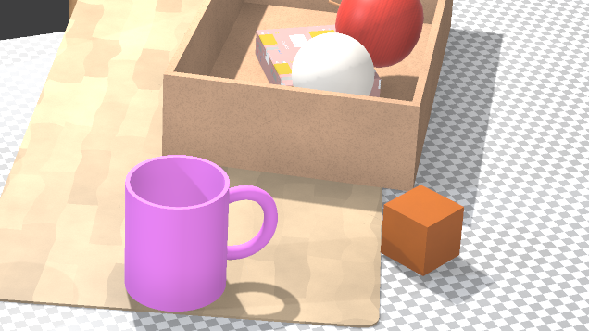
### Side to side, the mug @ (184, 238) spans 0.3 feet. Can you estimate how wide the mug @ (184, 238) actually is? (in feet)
0.3 feet.

